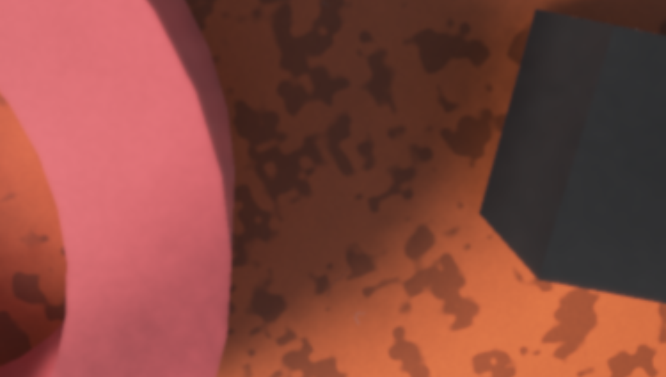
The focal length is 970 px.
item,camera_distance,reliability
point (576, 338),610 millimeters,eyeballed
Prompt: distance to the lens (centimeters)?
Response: 17.4 centimetres

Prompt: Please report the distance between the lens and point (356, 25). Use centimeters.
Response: 15.8 centimetres

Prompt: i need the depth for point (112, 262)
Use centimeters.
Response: 11.4 centimetres

